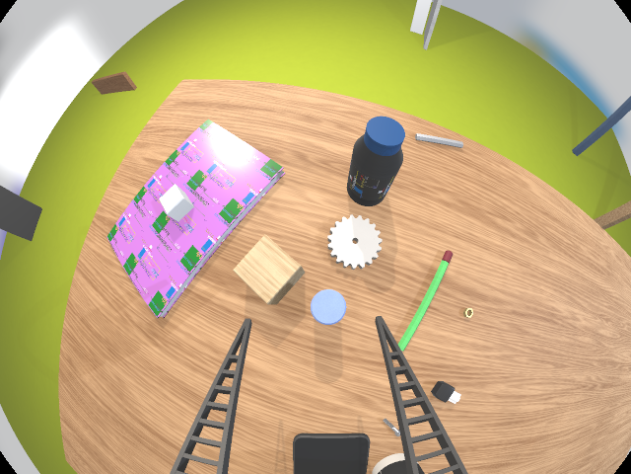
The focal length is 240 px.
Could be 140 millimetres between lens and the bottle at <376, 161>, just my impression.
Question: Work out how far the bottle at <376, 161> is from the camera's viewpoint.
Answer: 172 millimetres, roughly.

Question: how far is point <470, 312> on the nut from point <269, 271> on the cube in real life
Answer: Just about 208 millimetres.

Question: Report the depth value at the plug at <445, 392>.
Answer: I'd estimate 172 millimetres.

